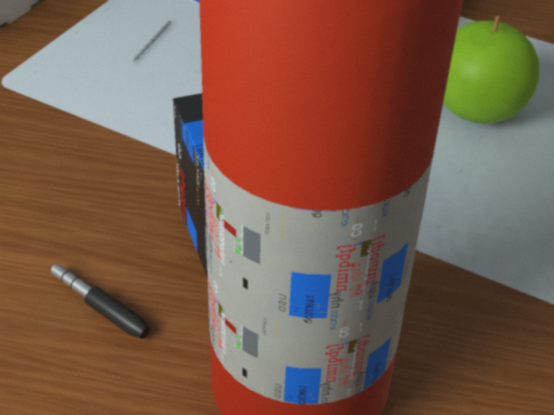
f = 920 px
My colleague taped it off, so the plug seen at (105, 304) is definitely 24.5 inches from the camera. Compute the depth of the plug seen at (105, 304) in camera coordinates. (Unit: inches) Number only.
24.5
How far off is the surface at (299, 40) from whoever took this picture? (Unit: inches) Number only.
14.1
